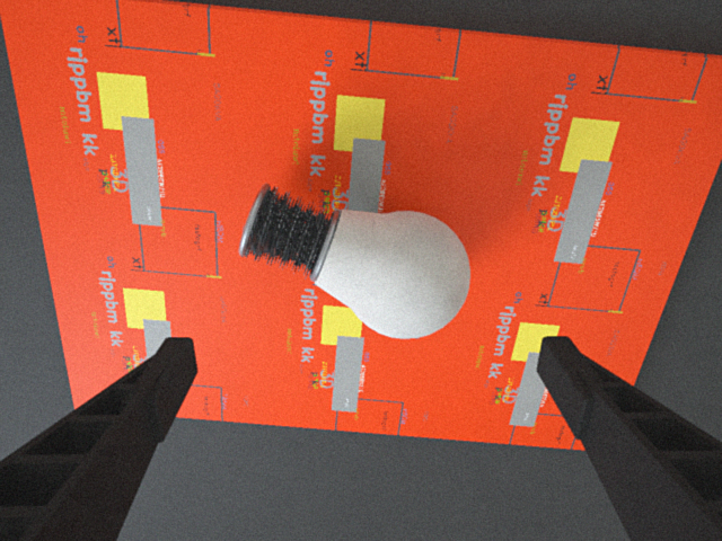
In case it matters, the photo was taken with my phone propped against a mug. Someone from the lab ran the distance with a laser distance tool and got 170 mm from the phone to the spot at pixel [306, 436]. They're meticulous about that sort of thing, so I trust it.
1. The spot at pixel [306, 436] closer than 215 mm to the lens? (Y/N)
Y
